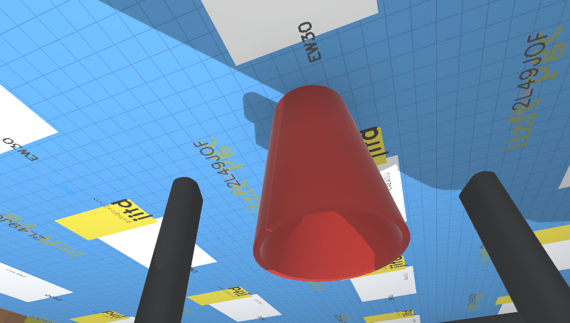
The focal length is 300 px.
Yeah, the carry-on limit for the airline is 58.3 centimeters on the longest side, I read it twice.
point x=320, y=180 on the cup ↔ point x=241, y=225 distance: 18.1 centimeters.
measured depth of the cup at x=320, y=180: 11.5 centimeters.
